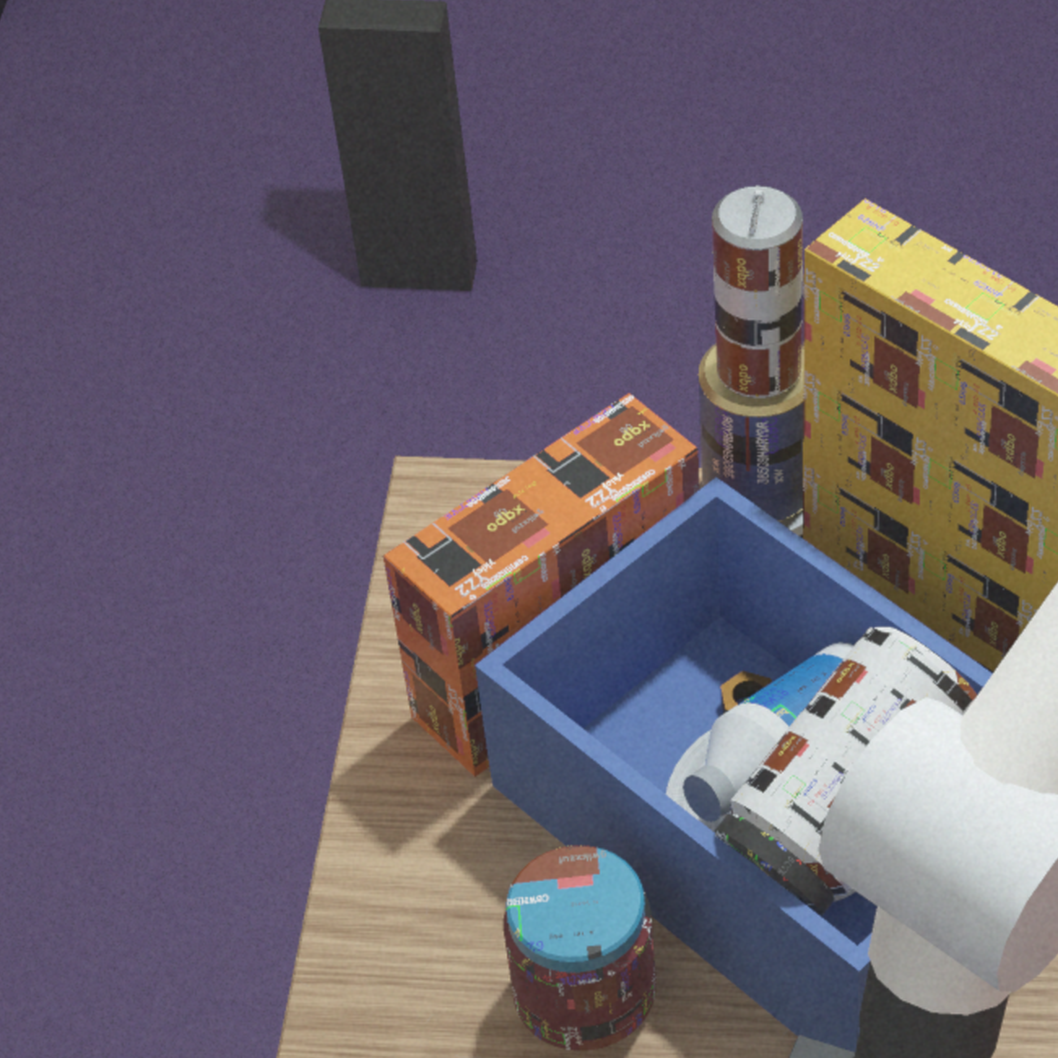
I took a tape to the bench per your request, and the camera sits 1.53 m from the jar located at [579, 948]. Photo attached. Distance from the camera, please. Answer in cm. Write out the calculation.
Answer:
Distance: about 153.0 cm (from the question)
So the depth is 153.0 cm.
